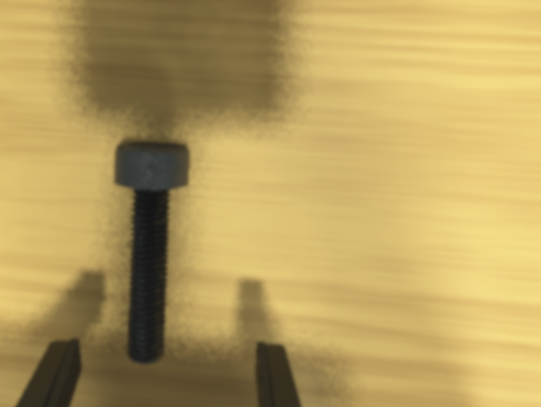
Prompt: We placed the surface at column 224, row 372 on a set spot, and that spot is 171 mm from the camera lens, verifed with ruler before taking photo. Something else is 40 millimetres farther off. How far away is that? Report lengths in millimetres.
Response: 211 millimetres

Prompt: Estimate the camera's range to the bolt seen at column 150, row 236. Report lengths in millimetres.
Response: 143 millimetres

